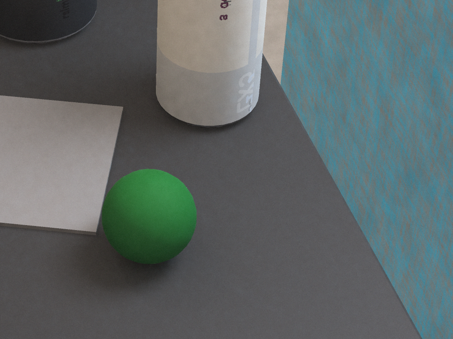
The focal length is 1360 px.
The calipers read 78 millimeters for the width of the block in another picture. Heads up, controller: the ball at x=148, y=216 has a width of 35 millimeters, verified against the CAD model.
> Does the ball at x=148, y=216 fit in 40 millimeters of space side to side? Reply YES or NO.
YES
